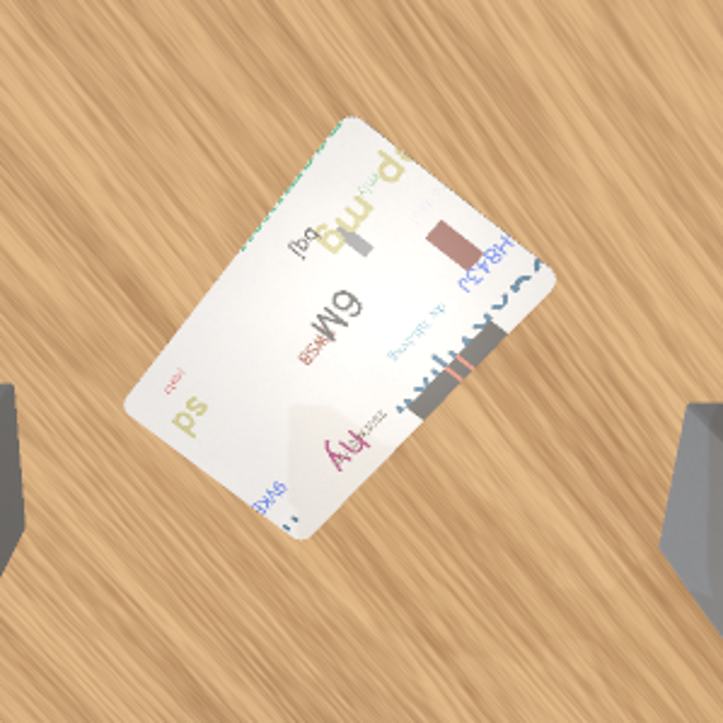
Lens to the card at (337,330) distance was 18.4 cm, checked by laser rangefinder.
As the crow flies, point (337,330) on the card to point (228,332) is 2.4 cm.
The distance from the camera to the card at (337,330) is 18.4 cm.
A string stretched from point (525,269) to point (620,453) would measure 4.6 cm.
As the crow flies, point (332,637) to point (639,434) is 8.8 cm.
